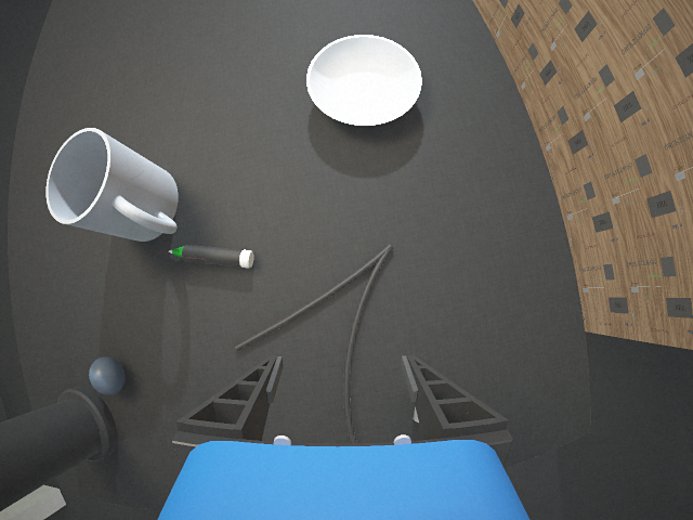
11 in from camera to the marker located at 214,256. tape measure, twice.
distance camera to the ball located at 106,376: 10 in
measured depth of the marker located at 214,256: 11 in
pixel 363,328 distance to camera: 11 in
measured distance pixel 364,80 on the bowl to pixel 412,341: 10 in
